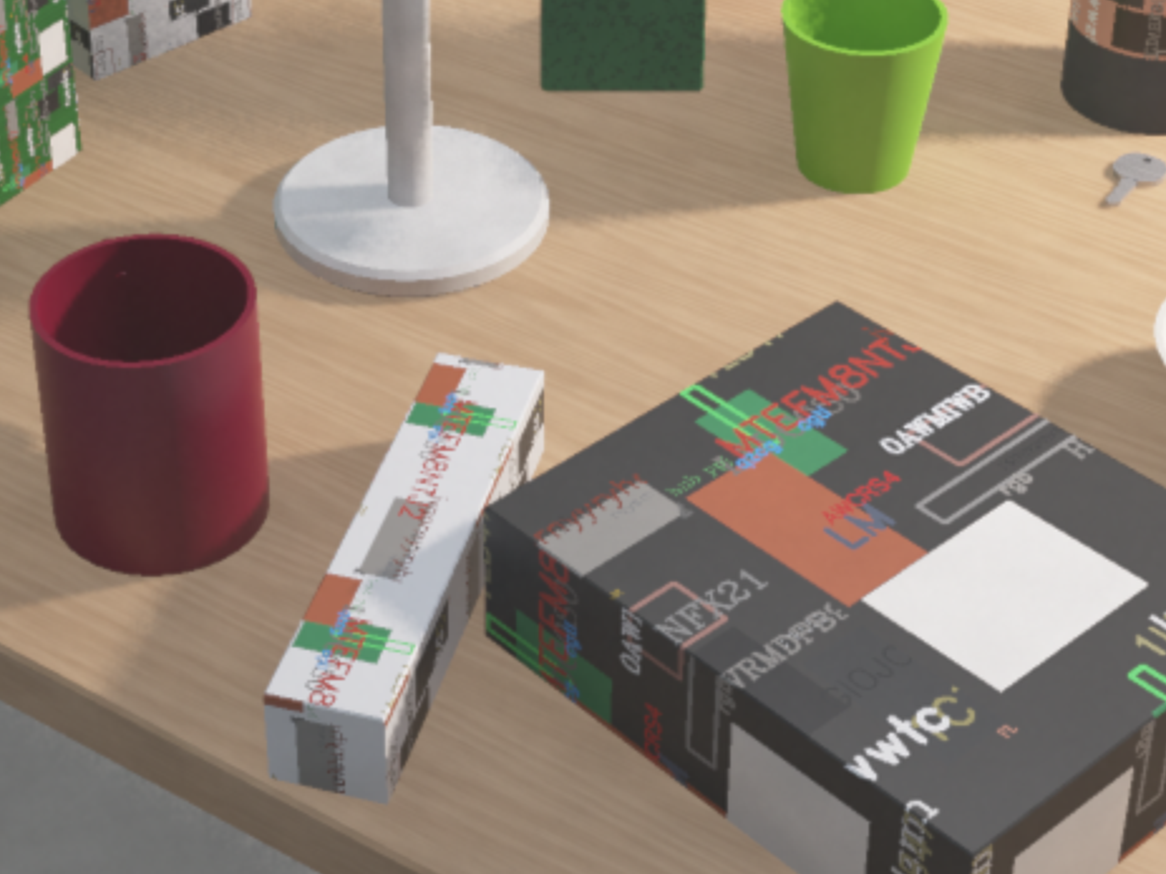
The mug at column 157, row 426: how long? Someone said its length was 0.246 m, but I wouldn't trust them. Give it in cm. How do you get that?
Depth ≈ 104.0 cm
Opposite edges: (136, 234), (167, 576)
Span in the image = √((167 - 136)² + (576 - 234)²) = 343 px
Focal length ≈ 2780 px
Physical span = depth · span in the image / focal length = 104.0 · 343 / 2780 = 12.8 cm
